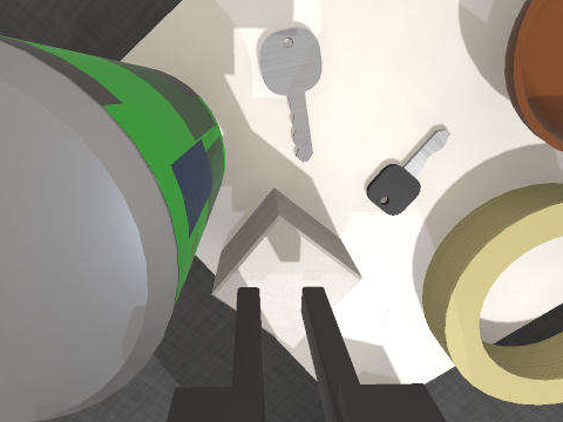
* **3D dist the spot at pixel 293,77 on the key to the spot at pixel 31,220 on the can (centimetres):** 12
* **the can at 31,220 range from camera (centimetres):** 5.3
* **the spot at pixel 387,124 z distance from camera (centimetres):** 16.3
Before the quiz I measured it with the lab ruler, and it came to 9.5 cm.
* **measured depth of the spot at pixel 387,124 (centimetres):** 9.5
